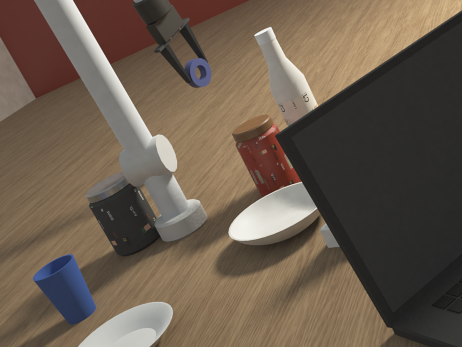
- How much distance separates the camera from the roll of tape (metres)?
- Approx. 1.592 metres
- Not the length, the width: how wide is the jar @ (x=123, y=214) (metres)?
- Approx. 0.087 metres
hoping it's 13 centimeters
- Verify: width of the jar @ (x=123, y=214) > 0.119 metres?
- Nope
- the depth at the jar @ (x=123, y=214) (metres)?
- Approx. 1.226 metres
